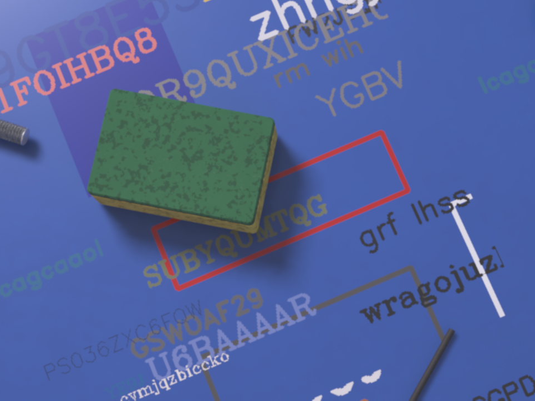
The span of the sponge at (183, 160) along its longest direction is 4.2 inches.
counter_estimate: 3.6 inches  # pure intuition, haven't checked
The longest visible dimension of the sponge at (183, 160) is 4.2 inches.
